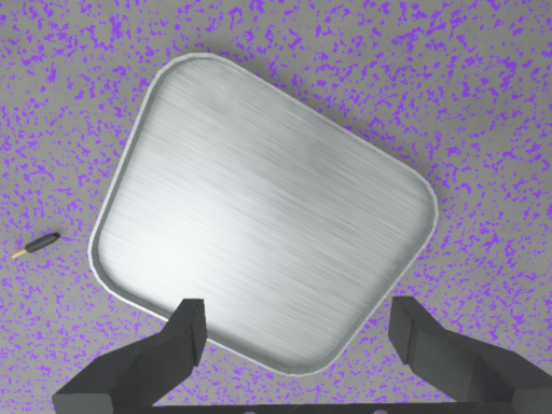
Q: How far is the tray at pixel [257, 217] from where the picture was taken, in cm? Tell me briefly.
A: It's about 21.7 centimetres away.
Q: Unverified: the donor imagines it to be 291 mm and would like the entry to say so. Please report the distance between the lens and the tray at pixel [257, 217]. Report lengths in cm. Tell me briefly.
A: 21.7 centimetres or so.
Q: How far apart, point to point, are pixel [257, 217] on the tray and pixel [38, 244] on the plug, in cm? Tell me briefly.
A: Around 17.7 centimetres, point to point.
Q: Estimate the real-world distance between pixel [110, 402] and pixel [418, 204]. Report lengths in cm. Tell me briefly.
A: I get 20.9 centimetres.
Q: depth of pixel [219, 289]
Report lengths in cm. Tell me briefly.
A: It's roughly 23.6 centimetres from the lens.
